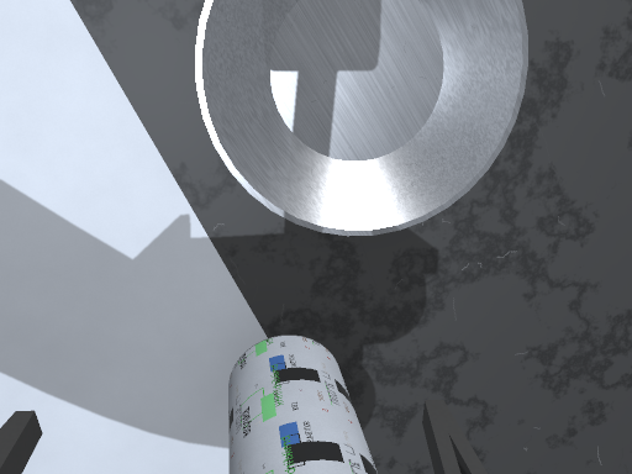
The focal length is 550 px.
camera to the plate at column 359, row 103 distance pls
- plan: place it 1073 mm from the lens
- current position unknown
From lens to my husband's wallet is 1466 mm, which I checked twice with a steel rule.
Its depth is about 276 mm.

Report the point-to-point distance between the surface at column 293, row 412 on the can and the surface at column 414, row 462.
They're about 154 mm apart.

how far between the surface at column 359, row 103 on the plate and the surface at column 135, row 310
Straight line: 163 mm.

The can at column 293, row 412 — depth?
Estimated at 243 mm.

